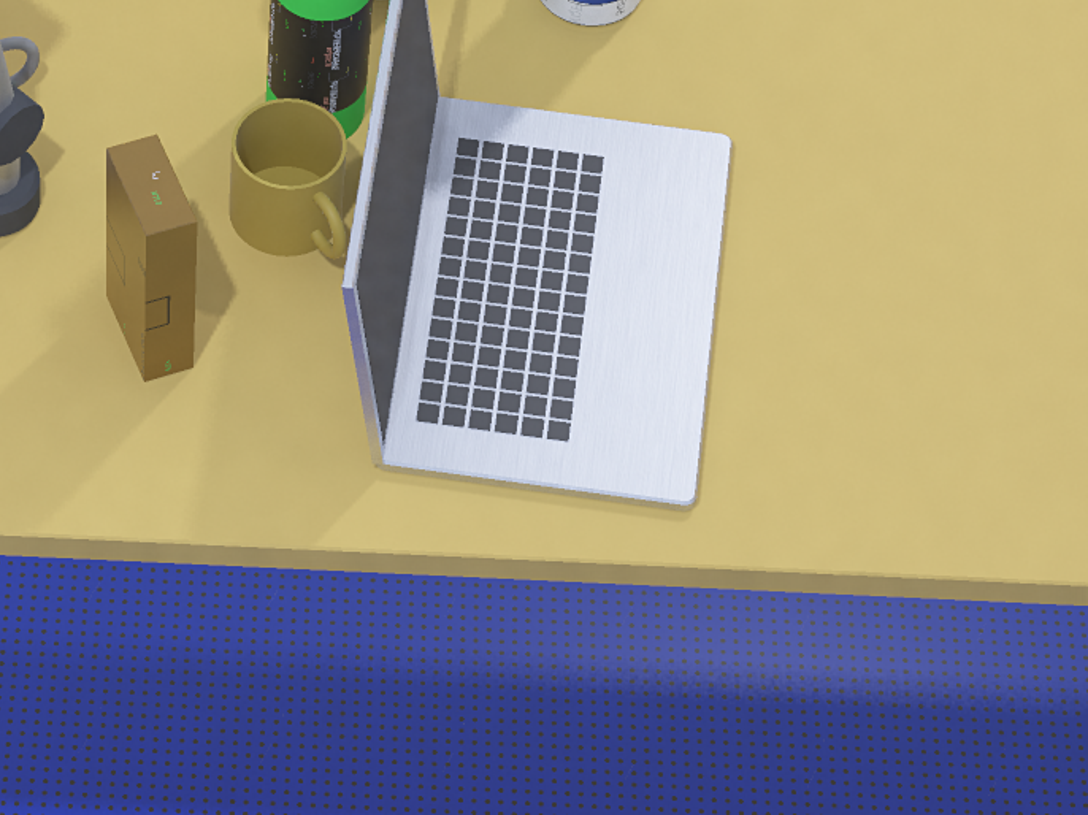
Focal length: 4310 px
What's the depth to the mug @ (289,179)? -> The mug @ (289,179) sits about 3.24 meters away.
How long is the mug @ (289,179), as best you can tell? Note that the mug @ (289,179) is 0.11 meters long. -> Based on your figure, 0.11 meters.
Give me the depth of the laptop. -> 3.01 meters.
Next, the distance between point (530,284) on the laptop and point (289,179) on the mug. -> Straight line: 0.19 meters.
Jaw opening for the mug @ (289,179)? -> 0.08 meters wide.
